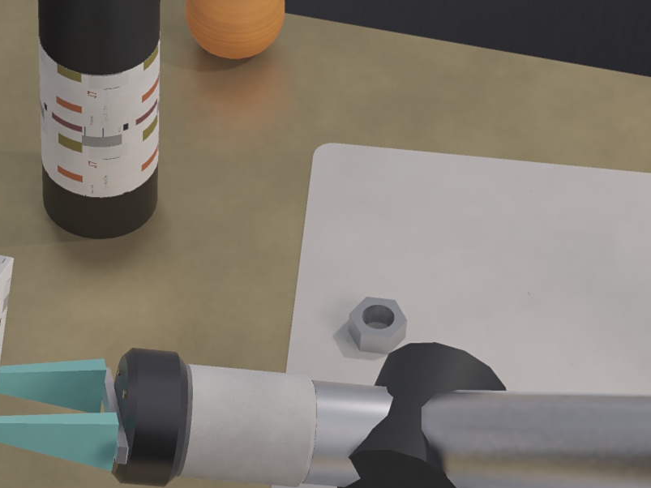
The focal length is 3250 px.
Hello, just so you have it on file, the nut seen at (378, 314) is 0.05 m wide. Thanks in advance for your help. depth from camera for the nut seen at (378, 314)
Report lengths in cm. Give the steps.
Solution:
True size ≈ 5.0 cm, as given
Endpoints: (349, 322), (405, 328)
Size in pixels = √((405 - 349)² + (328 - 322)²) = 56 px
Distance = focal length · true size / size in pixels = 3250 · 5.0 / 56 = 290.2 cm
